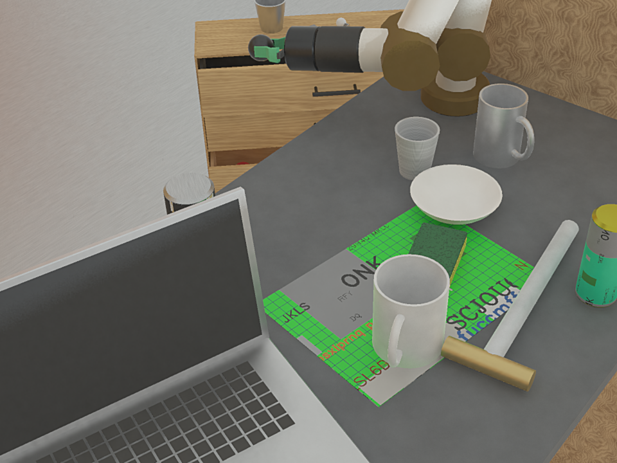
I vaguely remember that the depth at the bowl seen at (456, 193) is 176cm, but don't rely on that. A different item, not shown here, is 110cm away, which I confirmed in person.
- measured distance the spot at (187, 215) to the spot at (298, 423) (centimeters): 26
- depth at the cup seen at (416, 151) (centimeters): 135
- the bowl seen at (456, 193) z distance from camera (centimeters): 135
